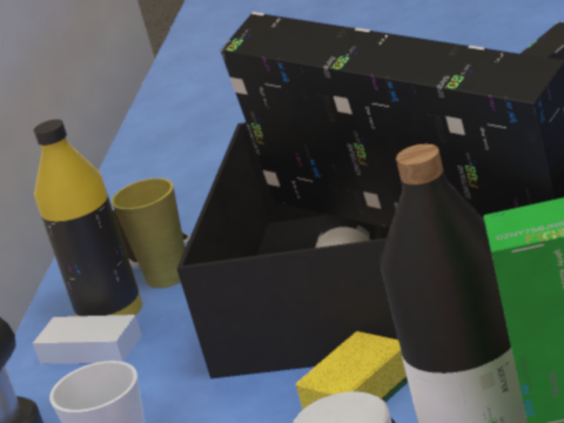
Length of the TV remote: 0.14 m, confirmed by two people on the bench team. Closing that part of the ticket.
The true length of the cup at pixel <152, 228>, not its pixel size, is 0.11 m.
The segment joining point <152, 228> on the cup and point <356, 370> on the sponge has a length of 0.35 m.
